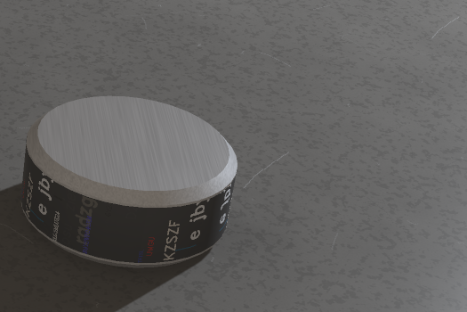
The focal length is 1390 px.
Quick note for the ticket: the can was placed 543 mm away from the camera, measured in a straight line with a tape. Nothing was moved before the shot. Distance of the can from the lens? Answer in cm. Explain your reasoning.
Depth = 54.3 cm (from the question)
No estimate is needed, so the answer is 54.3 cm.
